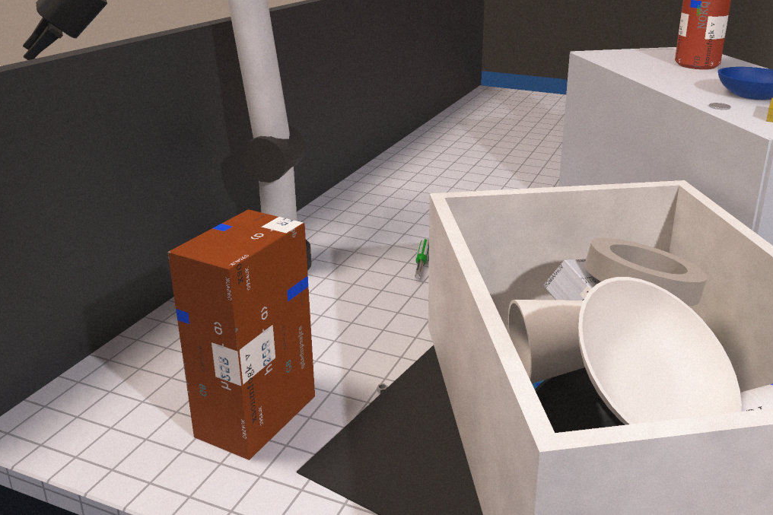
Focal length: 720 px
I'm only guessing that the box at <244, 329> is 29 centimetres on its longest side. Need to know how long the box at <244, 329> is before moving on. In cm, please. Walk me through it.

Depth ≈ 64.2 cm
Opposite edges: (235, 216), (249, 459)
Size in pixels = sqrt((249 - 235)^2 + (459 - 216)^2) = 243 px
True size = depth * size in pixels / focal length = 64.2 * 243 / 720 = 21.7 cm
